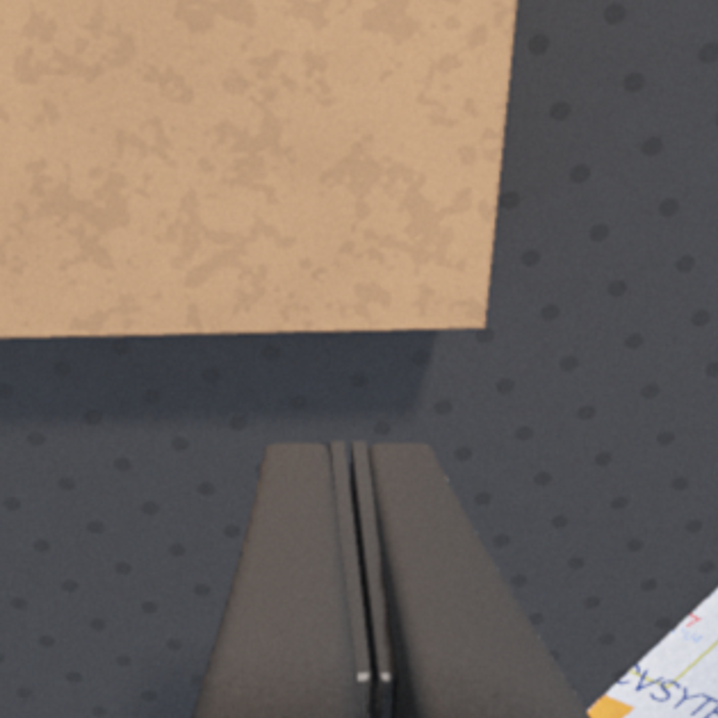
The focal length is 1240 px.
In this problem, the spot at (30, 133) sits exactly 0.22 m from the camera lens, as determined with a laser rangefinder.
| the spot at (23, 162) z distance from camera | 0.223 m. |
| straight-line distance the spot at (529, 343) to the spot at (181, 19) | 0.123 m. |
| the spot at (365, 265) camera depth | 0.242 m. |
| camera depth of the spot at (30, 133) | 0.22 m. |
